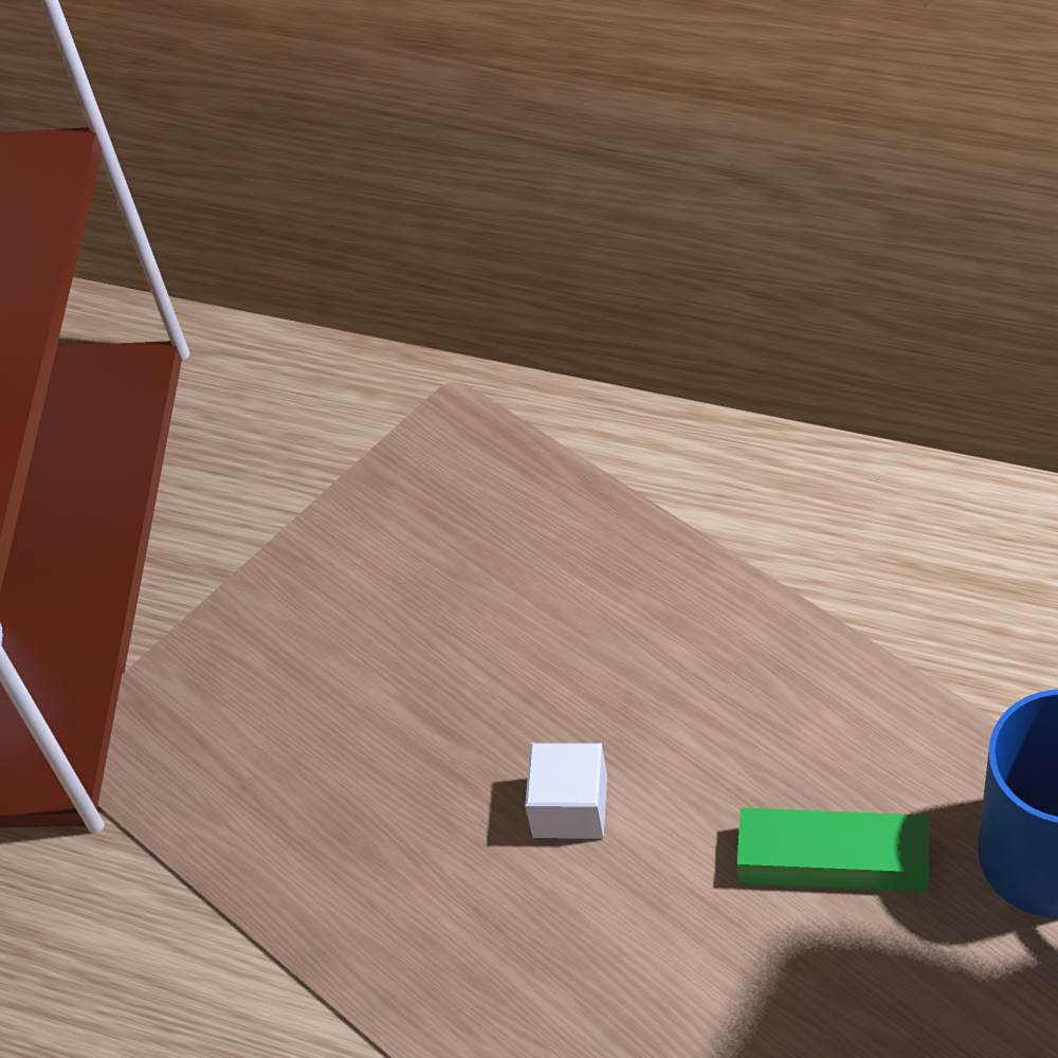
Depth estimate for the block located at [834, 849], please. Roughly 107.7 cm
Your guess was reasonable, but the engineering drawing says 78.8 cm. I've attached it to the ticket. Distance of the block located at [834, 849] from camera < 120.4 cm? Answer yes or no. Yes
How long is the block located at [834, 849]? Roughly 7 cm
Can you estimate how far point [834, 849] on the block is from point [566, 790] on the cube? Roughly 10.2 cm
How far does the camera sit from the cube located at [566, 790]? Roughly 80.2 cm
